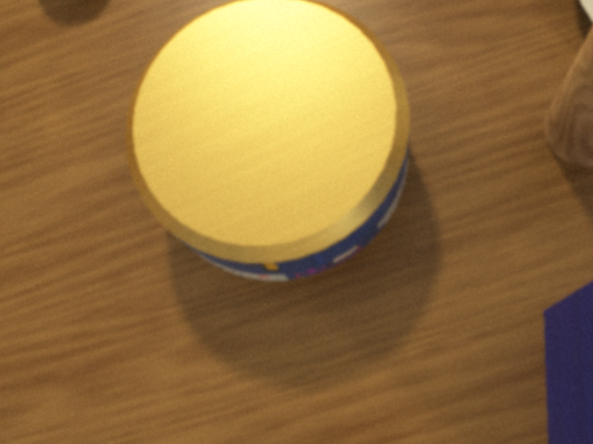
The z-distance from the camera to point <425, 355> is 196 mm.
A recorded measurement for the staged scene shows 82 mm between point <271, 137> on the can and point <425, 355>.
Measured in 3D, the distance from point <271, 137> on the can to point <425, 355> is 82 mm.
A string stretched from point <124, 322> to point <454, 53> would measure 145 mm.
